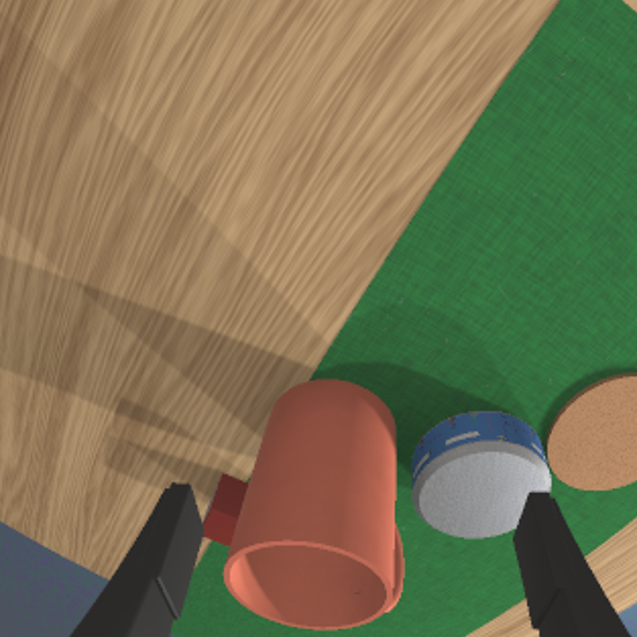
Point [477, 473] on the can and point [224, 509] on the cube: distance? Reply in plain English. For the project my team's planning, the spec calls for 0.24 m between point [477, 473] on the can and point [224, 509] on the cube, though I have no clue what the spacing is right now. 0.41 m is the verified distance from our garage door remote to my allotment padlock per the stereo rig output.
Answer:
0.16 m
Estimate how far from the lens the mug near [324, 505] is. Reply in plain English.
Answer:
Roughly 0.2 m from the viewpoint.
